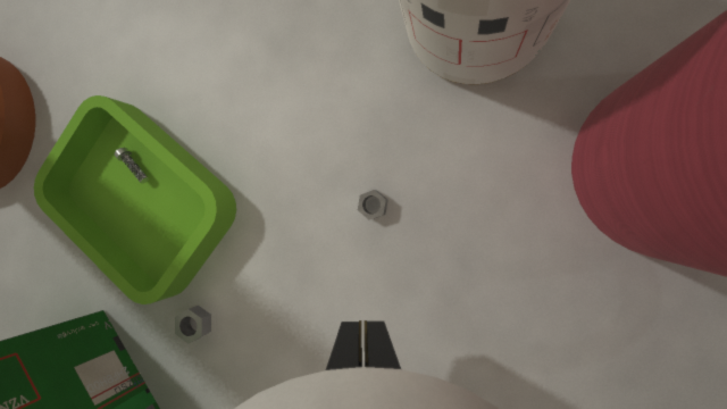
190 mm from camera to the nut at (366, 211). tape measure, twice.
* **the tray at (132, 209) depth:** 223 mm.
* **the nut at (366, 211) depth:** 190 mm.
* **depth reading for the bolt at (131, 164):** 216 mm.
